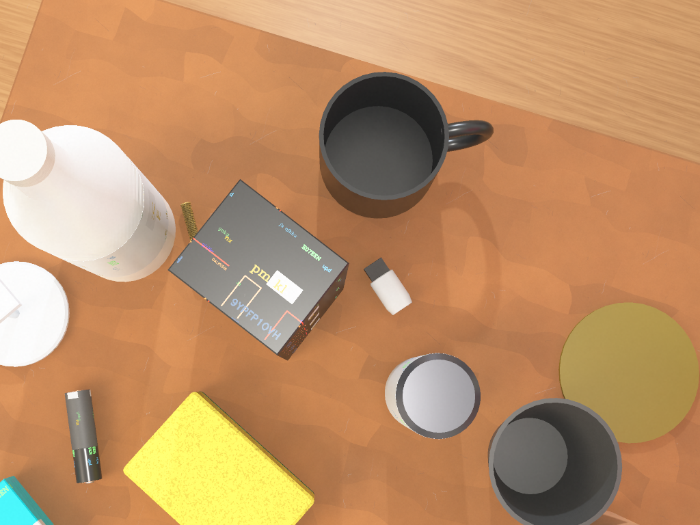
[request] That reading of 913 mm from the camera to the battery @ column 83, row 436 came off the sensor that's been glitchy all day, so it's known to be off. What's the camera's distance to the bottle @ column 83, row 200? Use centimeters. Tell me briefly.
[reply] Along the camera's viewing axis, the bottle @ column 83, row 200 is 62.2 centimetres out.
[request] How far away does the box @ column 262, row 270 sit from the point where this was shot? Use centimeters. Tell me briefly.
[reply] The box @ column 262, row 270 sits 65.1 centimetres from the camera.
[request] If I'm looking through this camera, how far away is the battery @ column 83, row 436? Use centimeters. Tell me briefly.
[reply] In camera coordinates, the battery @ column 83, row 436 has a depth of 81.3 centimetres.
